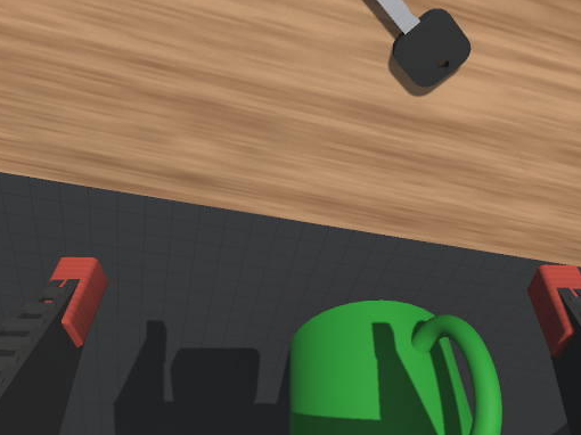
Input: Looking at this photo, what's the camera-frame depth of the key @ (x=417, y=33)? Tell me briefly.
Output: 0.152 m.
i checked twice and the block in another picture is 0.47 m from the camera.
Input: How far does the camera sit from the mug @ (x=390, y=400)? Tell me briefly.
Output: About 0.205 m from the camera.
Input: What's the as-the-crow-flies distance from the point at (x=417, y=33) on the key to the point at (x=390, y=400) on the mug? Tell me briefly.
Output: approx 0.147 m
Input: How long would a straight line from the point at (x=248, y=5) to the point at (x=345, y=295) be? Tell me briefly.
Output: Straight line: 0.146 m.
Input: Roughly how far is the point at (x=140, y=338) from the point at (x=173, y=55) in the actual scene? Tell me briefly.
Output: Just about 0.165 m.
